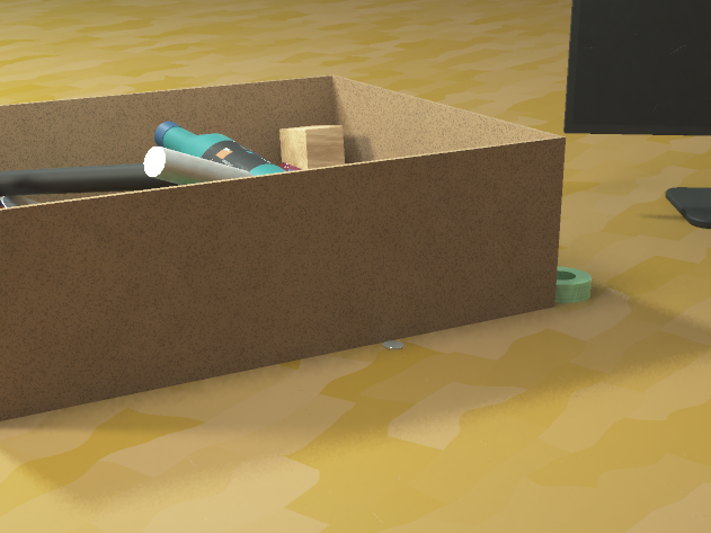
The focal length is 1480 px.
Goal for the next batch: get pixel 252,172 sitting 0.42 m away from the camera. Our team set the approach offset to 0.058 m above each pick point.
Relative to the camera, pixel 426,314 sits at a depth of 1.37 m.
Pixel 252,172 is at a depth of 1.37 m.
